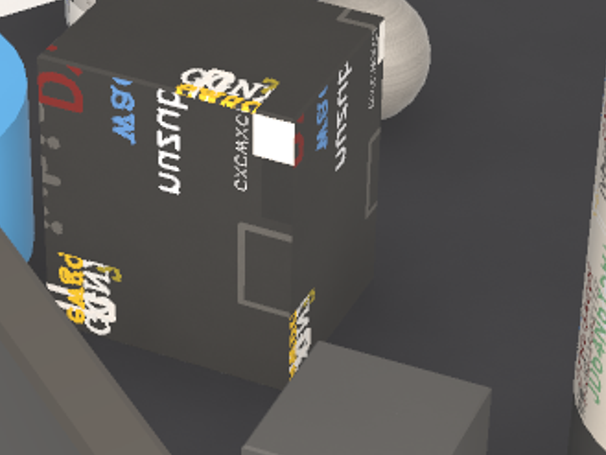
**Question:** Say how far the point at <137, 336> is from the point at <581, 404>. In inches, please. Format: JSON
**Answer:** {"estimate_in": 5.2}

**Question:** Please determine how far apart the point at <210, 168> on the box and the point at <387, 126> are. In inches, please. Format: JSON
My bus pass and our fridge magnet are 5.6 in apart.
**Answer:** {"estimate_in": 5.5}

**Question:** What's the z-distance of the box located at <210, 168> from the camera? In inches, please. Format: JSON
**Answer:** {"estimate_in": 23.7}

